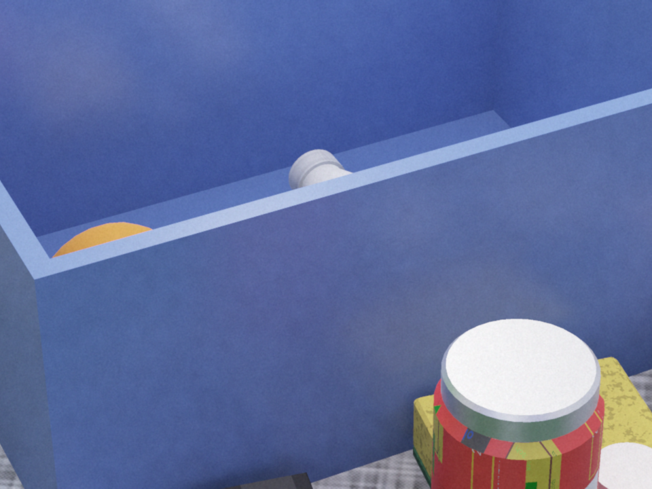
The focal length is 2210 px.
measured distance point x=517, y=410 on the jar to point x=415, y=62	44.1 centimeters
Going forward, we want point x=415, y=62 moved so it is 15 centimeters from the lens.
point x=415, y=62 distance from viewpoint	130 centimeters
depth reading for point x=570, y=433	90.8 centimeters
